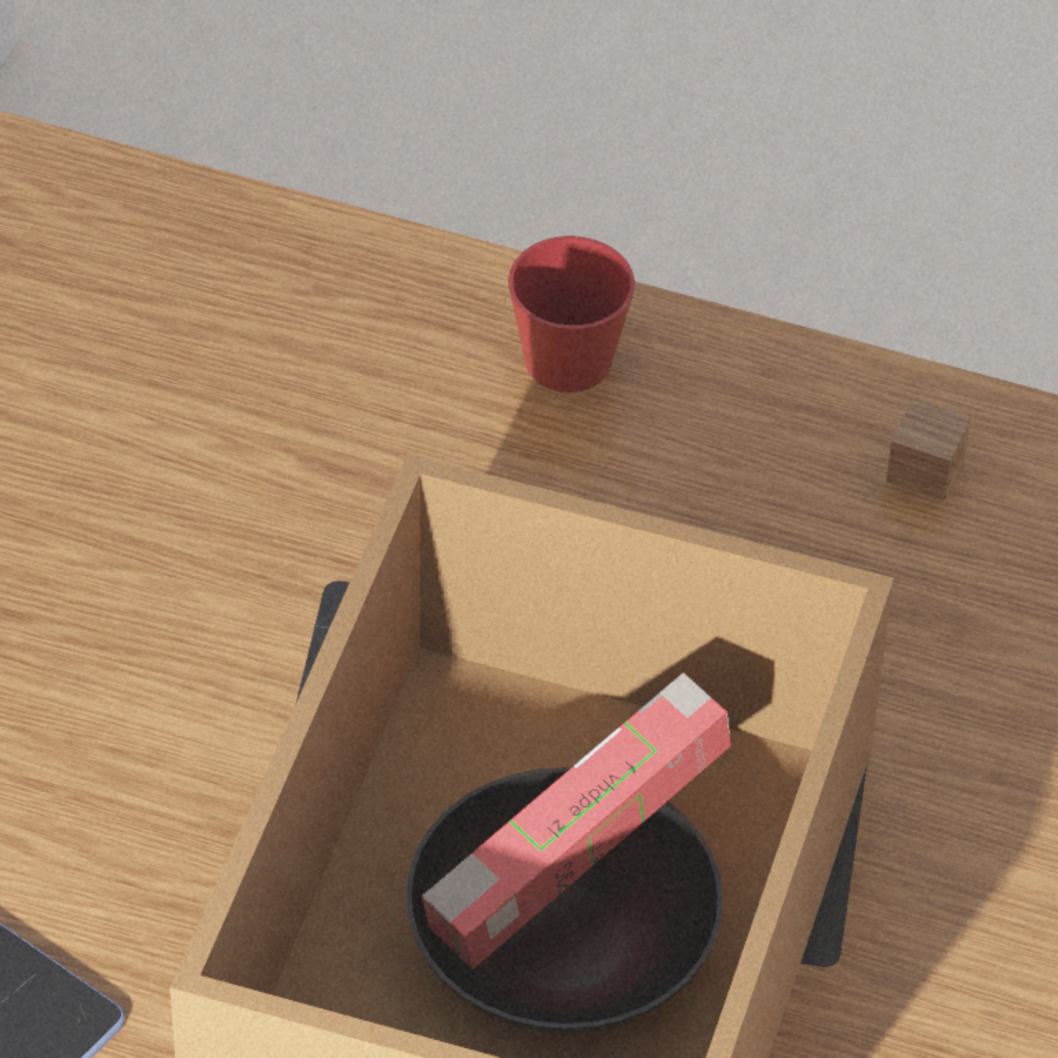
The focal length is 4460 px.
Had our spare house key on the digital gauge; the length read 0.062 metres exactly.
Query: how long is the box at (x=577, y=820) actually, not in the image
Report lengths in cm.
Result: around 21 cm
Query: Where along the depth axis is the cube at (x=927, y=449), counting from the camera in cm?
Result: around 285 cm
